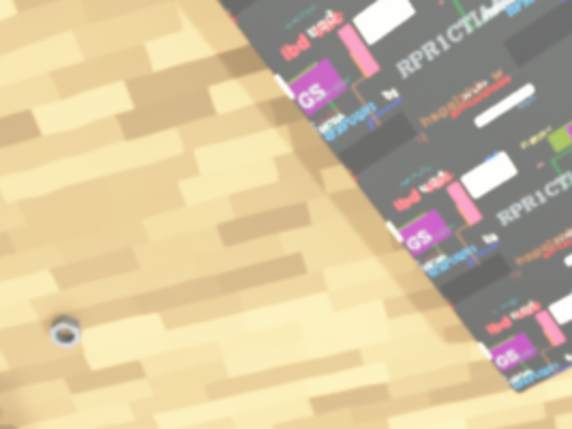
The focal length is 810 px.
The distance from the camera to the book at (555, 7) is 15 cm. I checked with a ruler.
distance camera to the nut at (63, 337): 19.9 cm
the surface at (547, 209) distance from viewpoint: 16.9 cm
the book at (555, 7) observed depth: 15 cm
